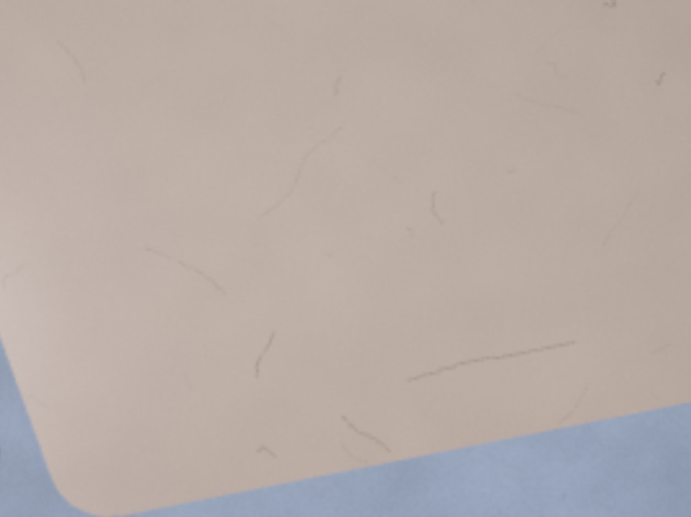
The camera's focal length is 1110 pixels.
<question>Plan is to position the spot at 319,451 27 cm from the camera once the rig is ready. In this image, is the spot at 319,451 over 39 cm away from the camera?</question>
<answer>no</answer>
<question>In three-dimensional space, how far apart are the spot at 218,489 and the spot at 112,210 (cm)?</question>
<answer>6.7</answer>
